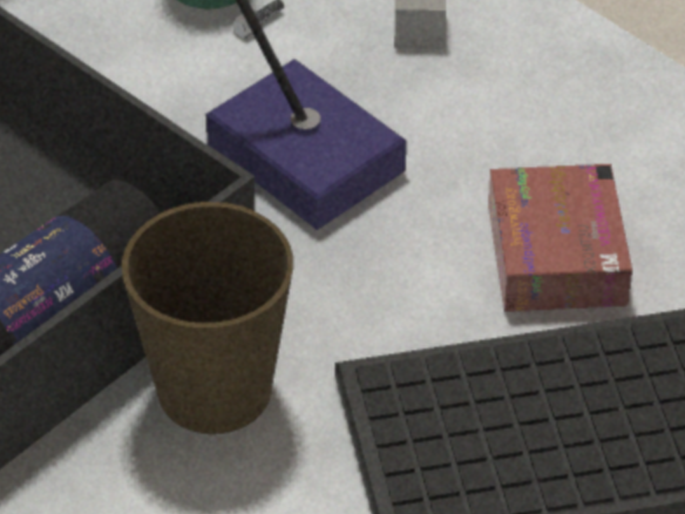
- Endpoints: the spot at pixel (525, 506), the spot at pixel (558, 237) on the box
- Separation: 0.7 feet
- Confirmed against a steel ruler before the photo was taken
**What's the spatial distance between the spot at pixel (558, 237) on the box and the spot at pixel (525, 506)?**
I get 0.7 feet.

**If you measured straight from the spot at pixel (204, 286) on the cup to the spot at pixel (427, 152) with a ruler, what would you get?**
It comes to 0.8 feet.

